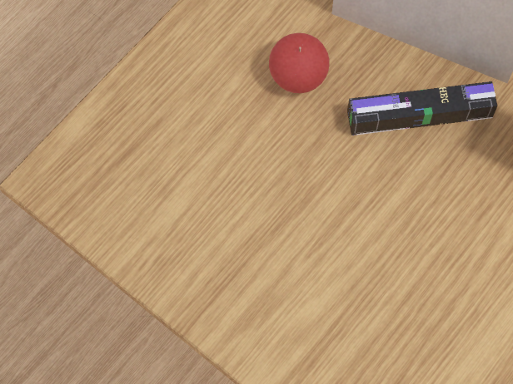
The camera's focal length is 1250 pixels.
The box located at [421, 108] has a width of 0.05 m.
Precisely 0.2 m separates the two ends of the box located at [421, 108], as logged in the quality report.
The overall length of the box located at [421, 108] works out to 0.2 m.
